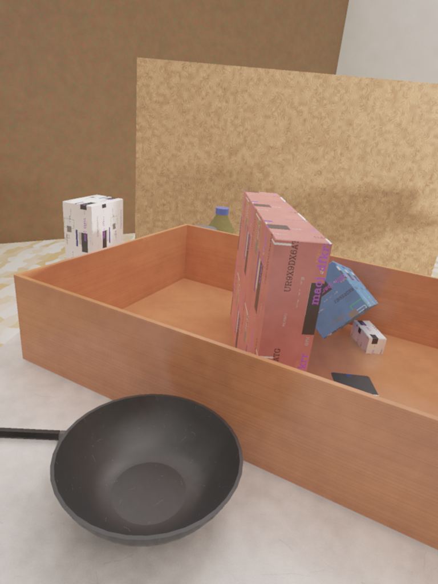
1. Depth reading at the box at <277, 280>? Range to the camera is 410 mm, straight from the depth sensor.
It's 410 mm away.
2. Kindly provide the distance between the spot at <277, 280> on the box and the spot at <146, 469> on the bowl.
It comes to 237 mm.
